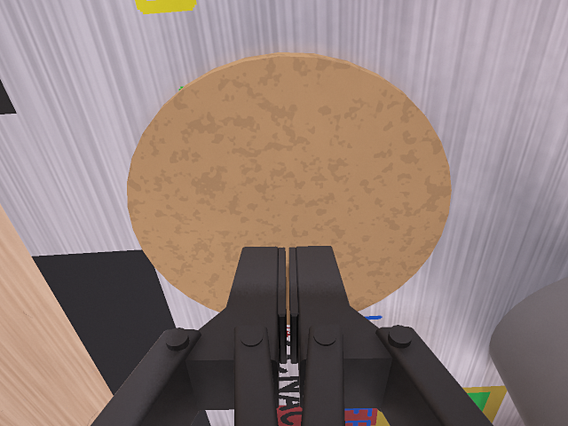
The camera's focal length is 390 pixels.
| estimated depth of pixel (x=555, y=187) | 12.1 centimeters |
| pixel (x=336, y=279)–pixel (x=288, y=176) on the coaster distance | 3.4 centimeters |
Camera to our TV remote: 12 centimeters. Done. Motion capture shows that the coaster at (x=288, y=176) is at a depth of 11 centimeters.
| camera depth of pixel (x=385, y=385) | 8 centimeters |
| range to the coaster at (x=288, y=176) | 11 centimeters |
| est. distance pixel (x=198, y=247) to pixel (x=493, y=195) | 9.2 centimeters |
